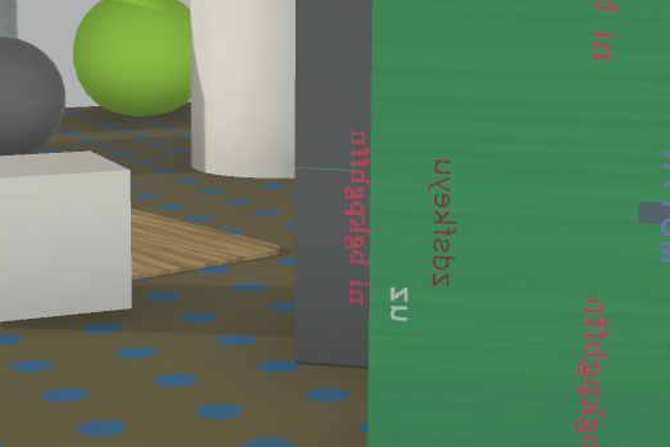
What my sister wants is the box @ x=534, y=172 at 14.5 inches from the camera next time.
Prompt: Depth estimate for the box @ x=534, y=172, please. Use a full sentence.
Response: Seen from the camera, the box @ x=534, y=172 lies at a depth of 11.9 inches.

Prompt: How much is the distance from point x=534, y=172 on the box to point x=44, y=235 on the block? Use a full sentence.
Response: The Euclidean distance from point x=534, y=172 on the box to point x=44, y=235 on the block measures 8.6 inches.

